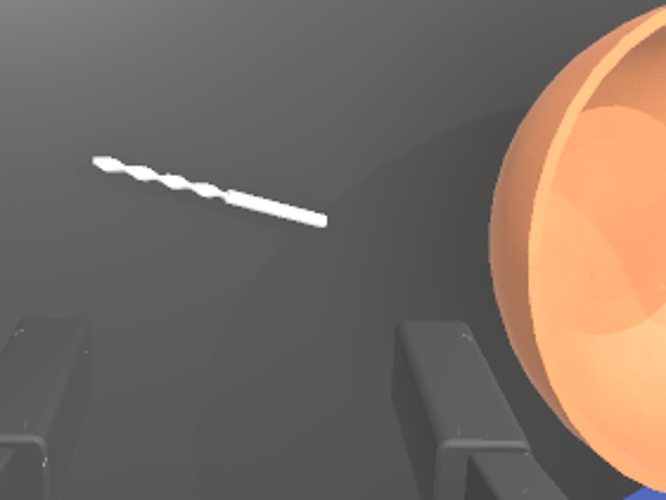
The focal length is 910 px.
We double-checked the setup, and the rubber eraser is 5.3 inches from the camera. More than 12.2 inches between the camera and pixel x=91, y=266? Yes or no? no
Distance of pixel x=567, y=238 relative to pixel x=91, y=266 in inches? 4.9
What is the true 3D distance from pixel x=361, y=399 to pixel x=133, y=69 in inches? 3.9
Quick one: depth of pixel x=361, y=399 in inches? 9.2
